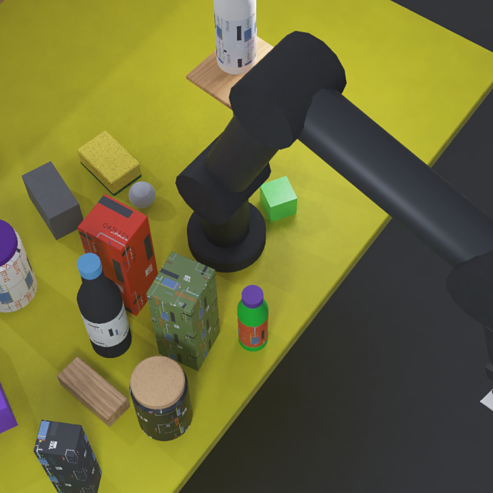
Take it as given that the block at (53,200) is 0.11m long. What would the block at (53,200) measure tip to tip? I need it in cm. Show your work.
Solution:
Actual size ≈ 11.0 cm (from the question)
No estimate is needed, so the answer is 11.0 cm.
